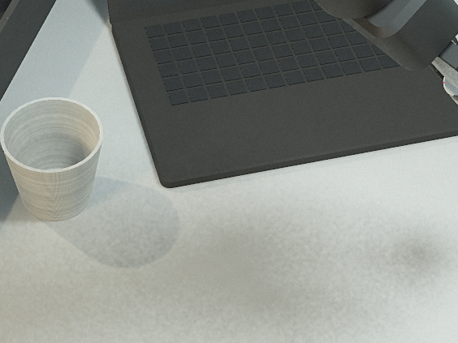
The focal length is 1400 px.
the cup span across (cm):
8
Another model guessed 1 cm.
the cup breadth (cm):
8
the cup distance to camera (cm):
125
